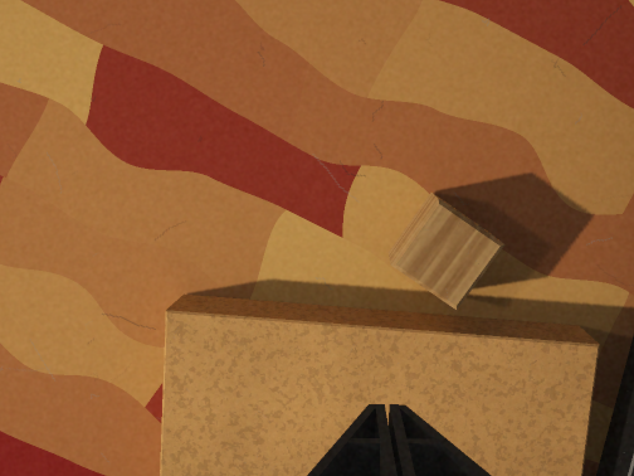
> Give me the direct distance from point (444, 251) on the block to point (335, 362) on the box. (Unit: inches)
~2.2 inches
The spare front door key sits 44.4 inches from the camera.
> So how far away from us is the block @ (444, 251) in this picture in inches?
~9.9 inches
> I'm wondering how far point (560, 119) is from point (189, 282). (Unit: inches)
~6.3 inches
